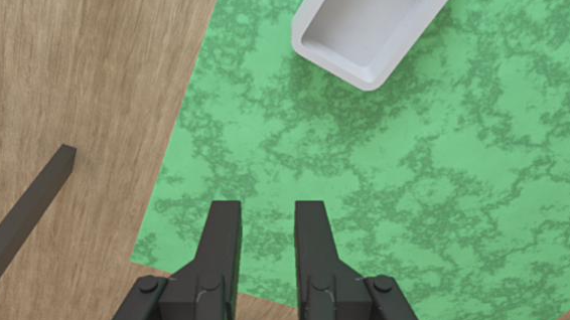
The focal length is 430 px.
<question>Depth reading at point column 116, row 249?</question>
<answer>About 69.7 inches.</answer>
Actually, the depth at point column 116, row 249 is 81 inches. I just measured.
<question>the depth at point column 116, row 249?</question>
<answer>The camera is 81 inches from point column 116, row 249.</answer>
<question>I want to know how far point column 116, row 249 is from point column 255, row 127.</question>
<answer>Straight line: 69.7 inches.</answer>
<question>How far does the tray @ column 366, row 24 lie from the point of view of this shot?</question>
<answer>The camera is 17.9 inches from the tray @ column 366, row 24.</answer>
